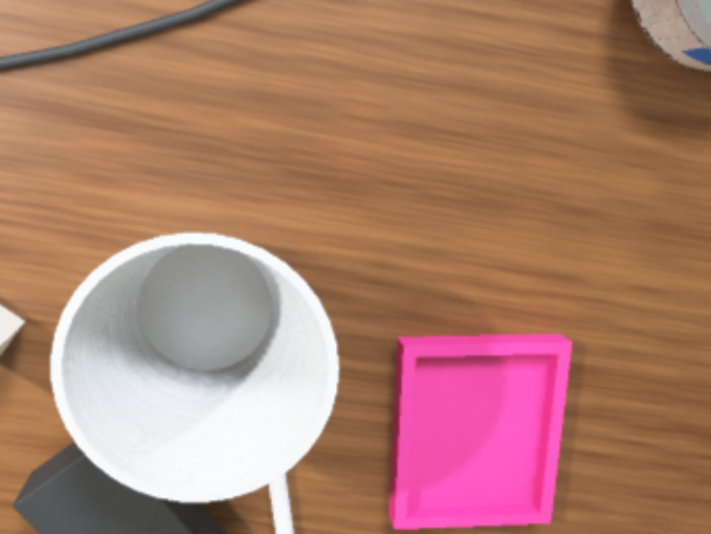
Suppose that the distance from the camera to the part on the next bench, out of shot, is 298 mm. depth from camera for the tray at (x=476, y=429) approx. 326 mm
